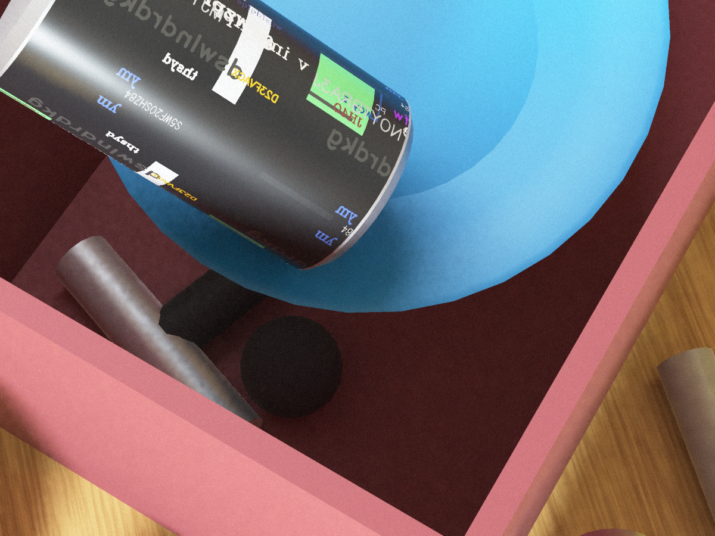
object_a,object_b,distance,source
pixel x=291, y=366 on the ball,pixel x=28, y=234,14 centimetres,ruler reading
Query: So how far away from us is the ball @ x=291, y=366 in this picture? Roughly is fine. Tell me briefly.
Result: The z-distance from the camera to the ball @ x=291, y=366 is 58 centimetres.
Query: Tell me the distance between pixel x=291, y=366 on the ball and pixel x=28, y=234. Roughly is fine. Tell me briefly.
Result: Going straight from pixel x=291, y=366 on the ball to pixel x=28, y=234 covers 14 centimetres.
